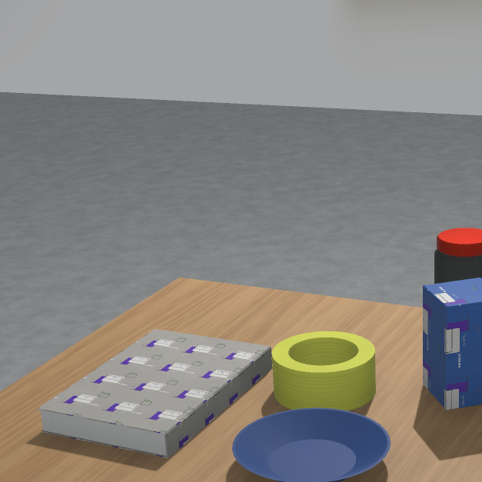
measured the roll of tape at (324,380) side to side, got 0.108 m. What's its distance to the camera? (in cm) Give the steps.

Actual size: about 10.8 cm, as given
Opposite edges: (273, 371), (374, 371)
Size in pixels = 374 - 273 = 101 px
Focal length: about 1150 px
Depth = focal length * actual size / size in pixels = 1150 * 10.8 / 101 = 123.0 cm
